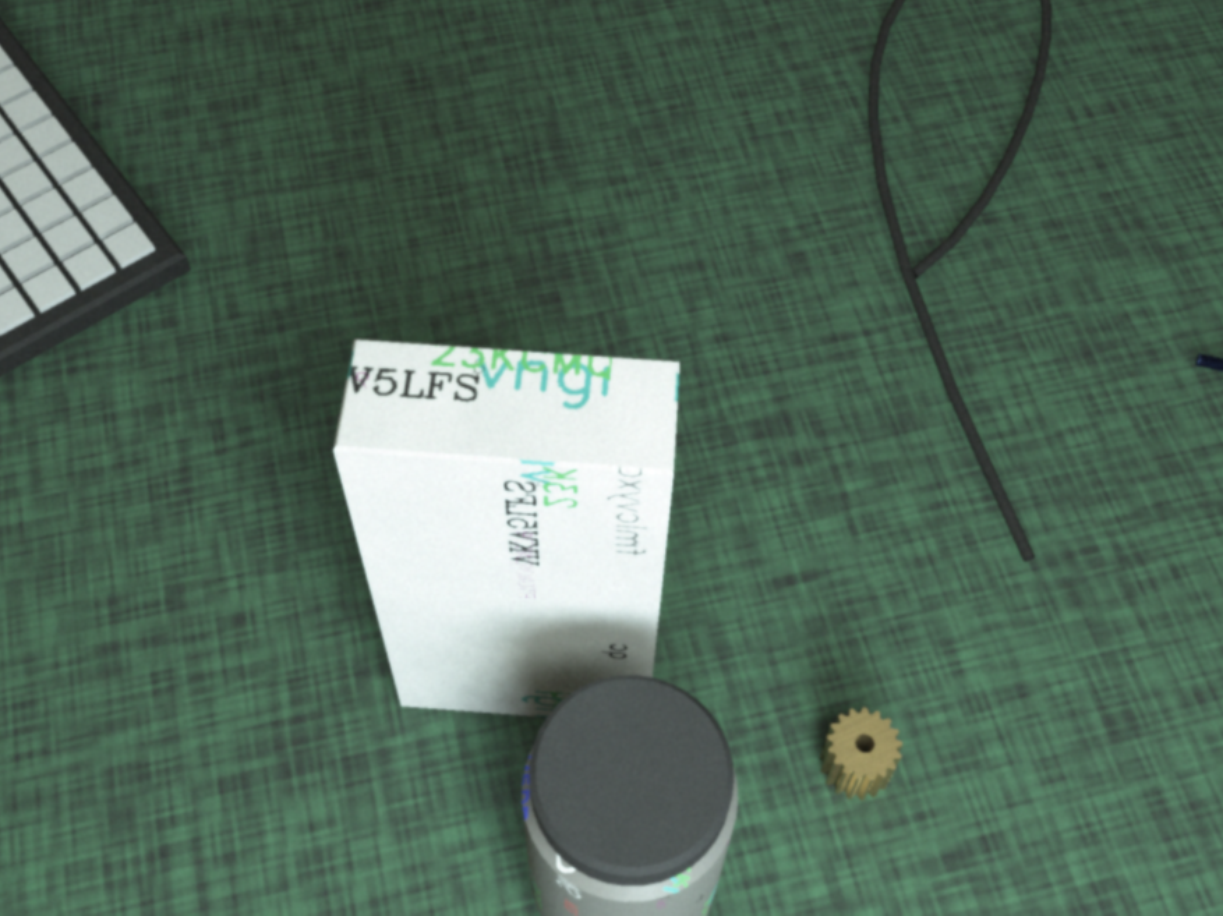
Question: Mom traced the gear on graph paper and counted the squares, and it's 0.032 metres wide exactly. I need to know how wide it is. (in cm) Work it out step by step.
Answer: True size = 3.2 cm (your figure)
There's nothing to calculate: the width is 3.2 cm.
